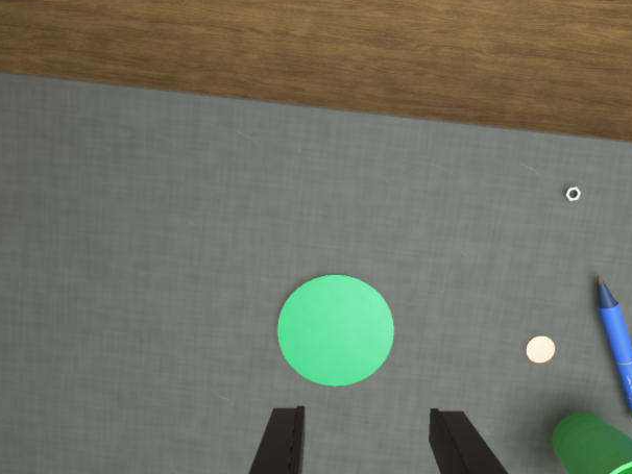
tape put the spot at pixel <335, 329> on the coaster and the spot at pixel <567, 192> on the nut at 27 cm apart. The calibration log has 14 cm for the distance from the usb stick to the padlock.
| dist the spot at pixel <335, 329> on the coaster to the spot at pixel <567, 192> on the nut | 27 cm |
